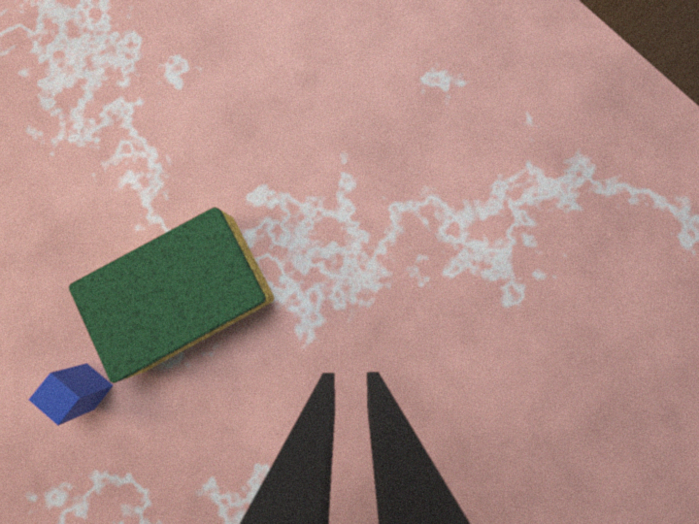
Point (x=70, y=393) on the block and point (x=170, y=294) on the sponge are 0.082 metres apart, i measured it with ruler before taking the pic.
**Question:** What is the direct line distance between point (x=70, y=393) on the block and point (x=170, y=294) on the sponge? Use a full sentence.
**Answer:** The vector from point (x=70, y=393) on the block to point (x=170, y=294) on the sponge has a length of 0.082 metres.

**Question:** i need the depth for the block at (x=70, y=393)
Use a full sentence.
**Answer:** The camera is separated from the block at (x=70, y=393) by 0.189 metres.

